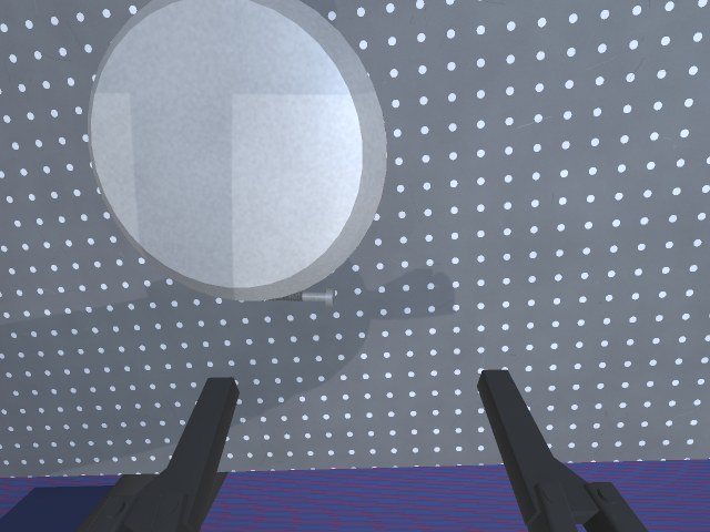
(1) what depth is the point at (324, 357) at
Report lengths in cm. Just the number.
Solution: 21.2
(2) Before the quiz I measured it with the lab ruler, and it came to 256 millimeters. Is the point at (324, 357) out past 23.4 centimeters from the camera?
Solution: Yes.
